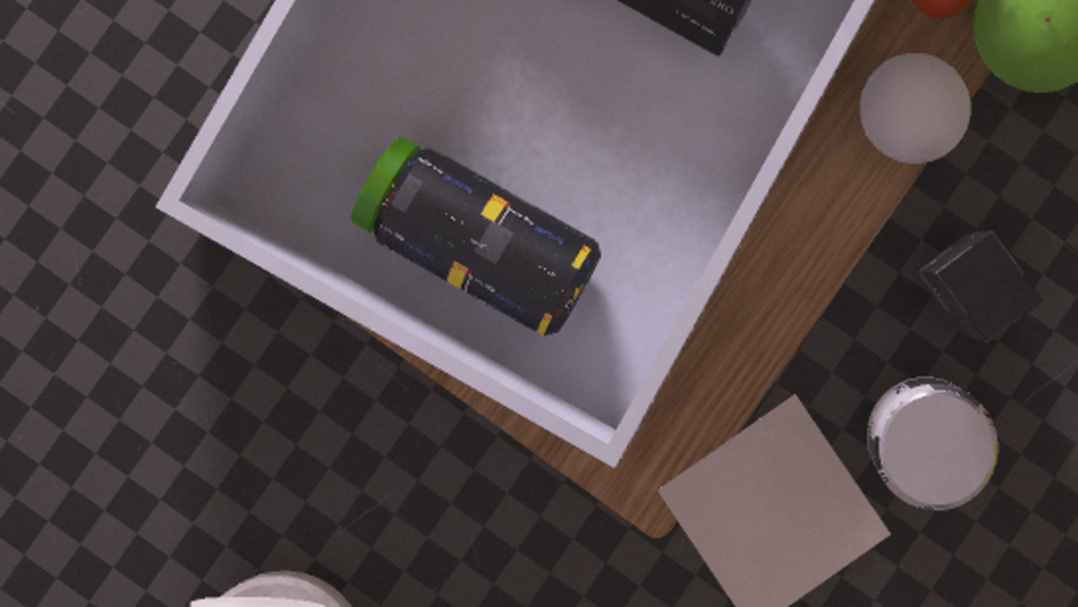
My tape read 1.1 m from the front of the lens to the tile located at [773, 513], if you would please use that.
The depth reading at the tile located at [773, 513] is 1.1 m.
